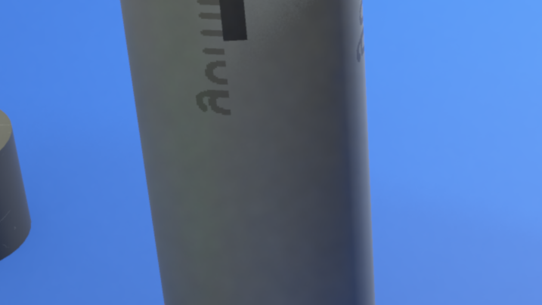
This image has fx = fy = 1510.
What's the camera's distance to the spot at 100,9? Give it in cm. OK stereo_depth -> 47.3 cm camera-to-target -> 47.3
